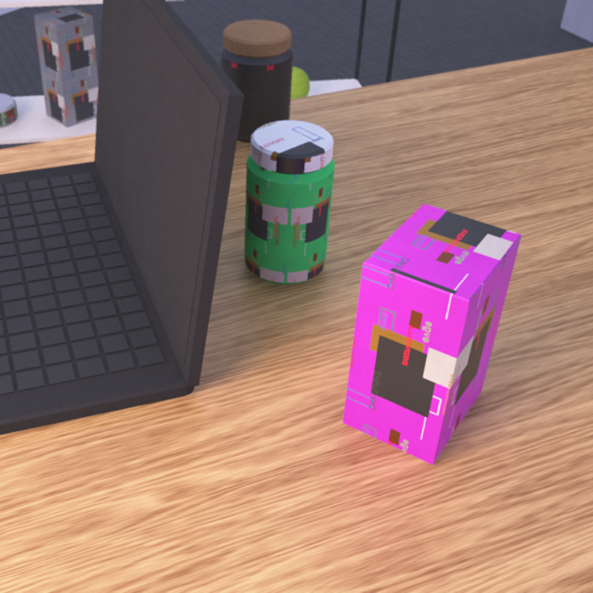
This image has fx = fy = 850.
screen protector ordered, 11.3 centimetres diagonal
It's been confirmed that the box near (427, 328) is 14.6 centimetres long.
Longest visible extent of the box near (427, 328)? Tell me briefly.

From what you told me, 14.6 centimetres.

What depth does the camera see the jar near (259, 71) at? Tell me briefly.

It's 81 centimetres away.

